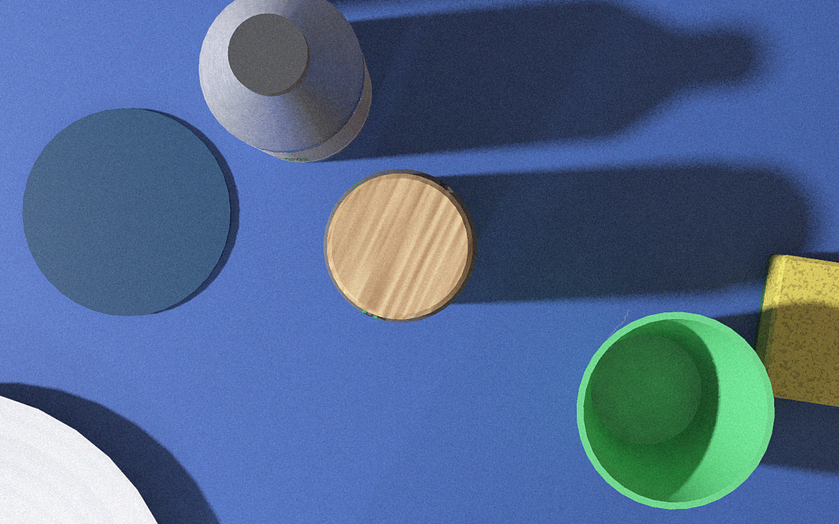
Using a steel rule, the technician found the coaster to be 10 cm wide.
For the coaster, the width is 10 cm.
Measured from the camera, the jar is 58.2 cm away.
